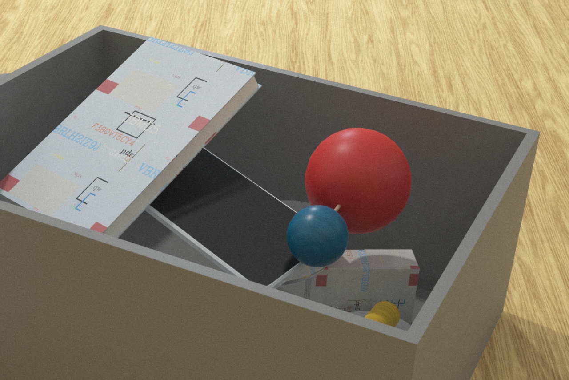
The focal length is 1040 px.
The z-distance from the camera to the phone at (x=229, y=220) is 751 millimeters.
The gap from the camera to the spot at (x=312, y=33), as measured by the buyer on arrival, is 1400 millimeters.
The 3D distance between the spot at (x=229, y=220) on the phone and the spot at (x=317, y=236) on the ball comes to 84 millimeters.
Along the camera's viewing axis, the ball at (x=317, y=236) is 685 millimeters out.
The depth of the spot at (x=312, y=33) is 1400 millimeters.
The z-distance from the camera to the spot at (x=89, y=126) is 797 millimeters.
